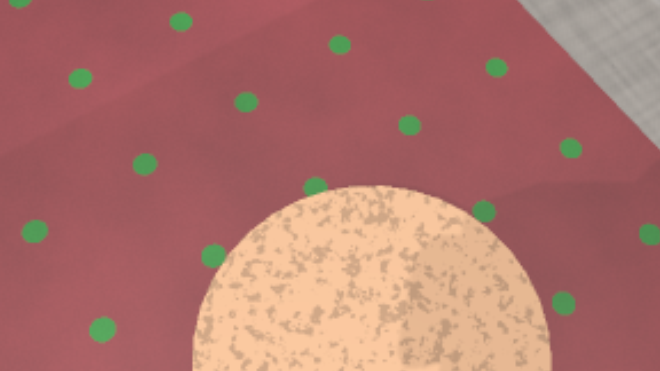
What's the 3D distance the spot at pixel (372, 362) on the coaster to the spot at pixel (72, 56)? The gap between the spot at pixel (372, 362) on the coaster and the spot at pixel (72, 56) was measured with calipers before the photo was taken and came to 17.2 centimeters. 17.2 centimeters
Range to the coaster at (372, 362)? 31.9 centimeters
